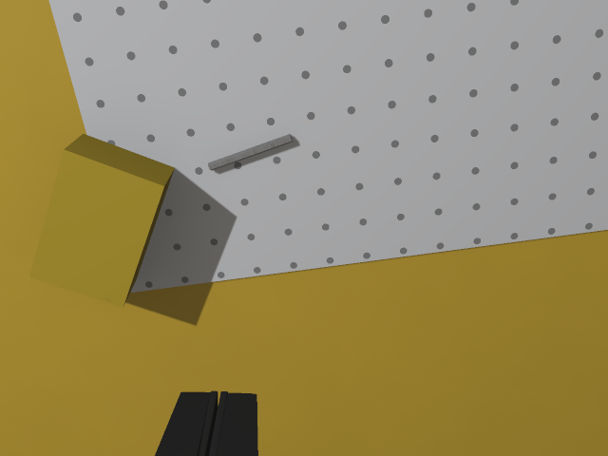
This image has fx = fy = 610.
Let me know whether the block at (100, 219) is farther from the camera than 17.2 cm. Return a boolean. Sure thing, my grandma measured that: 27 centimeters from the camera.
true
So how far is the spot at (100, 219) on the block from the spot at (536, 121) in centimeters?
20.3 cm
